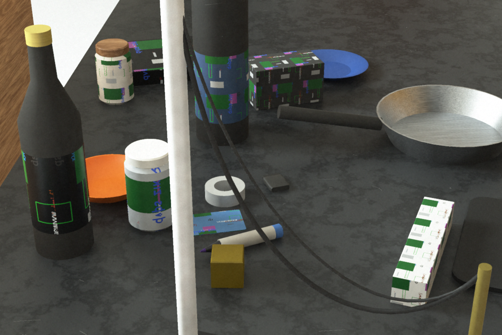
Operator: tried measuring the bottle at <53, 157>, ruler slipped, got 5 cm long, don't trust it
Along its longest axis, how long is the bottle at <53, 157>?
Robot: 31 cm
